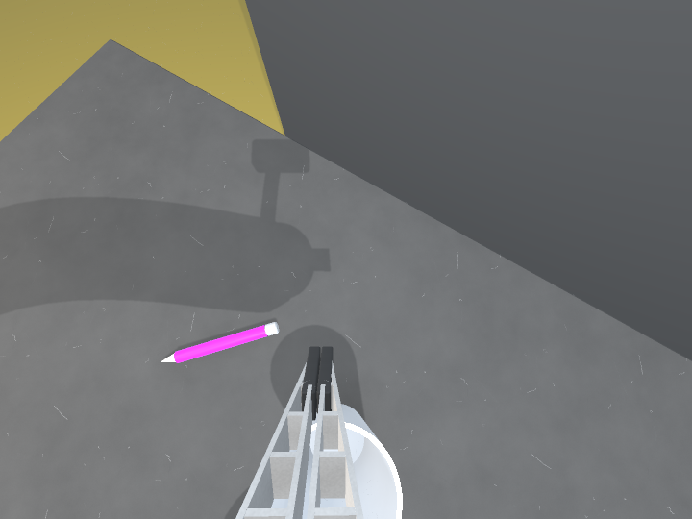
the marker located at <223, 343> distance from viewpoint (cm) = 28.6
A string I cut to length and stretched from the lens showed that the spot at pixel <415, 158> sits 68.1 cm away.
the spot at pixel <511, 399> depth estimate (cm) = 28.6
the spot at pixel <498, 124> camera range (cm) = 49.1
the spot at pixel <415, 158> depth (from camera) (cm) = 68.1
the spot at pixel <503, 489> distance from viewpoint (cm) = 26.6
